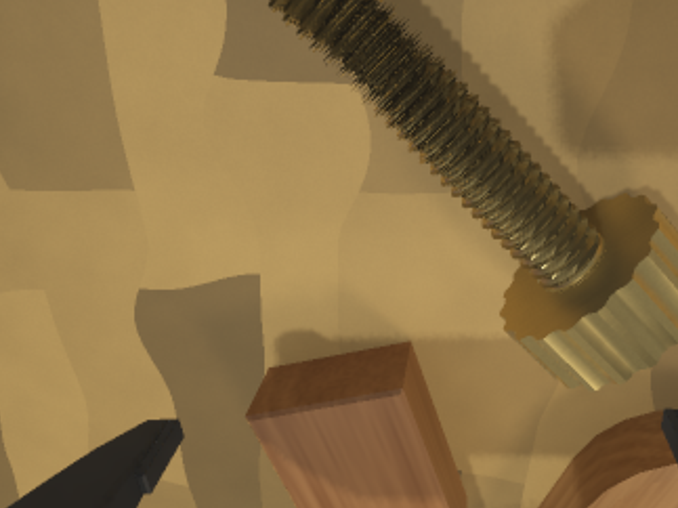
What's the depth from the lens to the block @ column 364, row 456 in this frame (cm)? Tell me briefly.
It's 18 centimeters away.
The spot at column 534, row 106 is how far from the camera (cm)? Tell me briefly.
About 14.4 centimeters.
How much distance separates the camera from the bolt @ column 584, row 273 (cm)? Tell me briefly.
The bolt @ column 584, row 273 sits about 12.7 centimeters away.
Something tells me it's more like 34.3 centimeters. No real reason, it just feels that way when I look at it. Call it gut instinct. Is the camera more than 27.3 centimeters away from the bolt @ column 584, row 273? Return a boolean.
False
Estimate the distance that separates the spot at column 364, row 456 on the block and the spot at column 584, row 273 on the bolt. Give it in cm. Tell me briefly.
9.2 centimeters or so.
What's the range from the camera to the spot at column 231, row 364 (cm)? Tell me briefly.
Around 20.6 centimeters.
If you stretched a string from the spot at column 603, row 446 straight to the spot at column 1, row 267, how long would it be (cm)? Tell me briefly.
Just about 20.1 centimeters.
